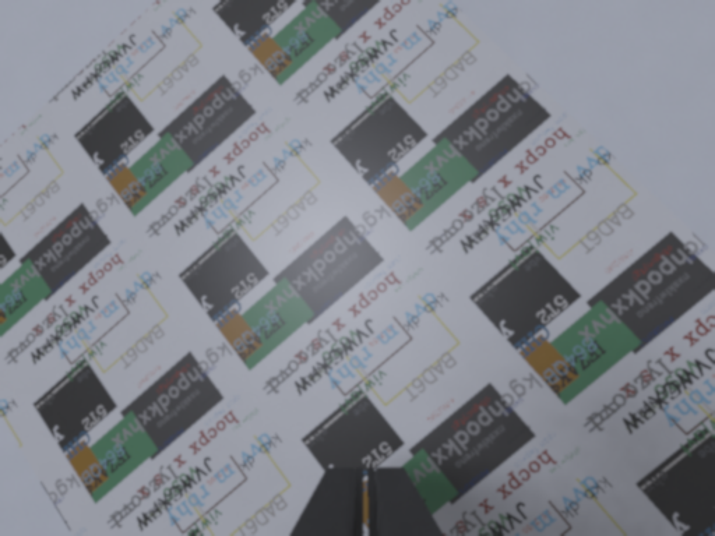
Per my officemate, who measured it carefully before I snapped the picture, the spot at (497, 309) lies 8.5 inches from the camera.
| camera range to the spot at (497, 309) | 8.5 inches |
